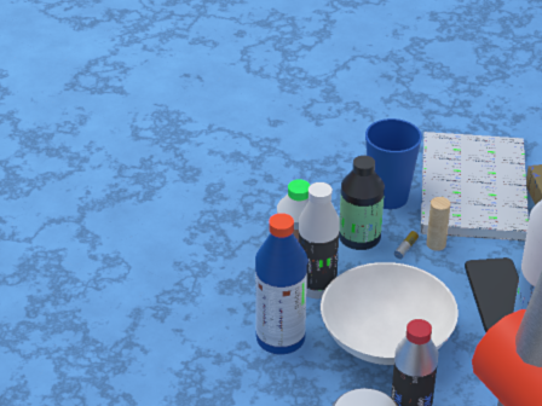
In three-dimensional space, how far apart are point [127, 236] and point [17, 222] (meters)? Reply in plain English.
The Euclidean distance from point [127, 236] to point [17, 222] measures 0.16 m.
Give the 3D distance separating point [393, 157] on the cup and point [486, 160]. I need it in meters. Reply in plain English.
The straight-line distance between point [393, 157] on the cup and point [486, 160] is 0.2 m.
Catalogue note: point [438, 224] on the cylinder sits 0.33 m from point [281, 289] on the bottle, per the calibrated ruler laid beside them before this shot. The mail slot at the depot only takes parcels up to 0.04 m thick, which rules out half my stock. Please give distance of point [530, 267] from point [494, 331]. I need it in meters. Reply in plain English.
Taking depth into account, point [530, 267] and point [494, 331] are 0.18 m apart.
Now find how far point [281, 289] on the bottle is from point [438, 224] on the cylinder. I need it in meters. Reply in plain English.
Measured point to point, point [438, 224] on the cylinder and point [281, 289] on the bottle are 0.33 m apart.
